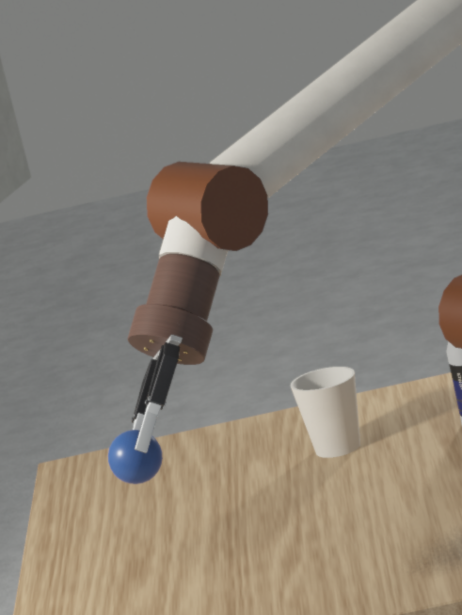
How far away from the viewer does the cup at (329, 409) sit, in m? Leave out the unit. 3.12
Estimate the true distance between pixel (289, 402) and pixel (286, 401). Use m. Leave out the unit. 0.02
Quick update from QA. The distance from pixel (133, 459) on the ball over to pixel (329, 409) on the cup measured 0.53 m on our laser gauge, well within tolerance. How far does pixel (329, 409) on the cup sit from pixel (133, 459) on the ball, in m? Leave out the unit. 0.53
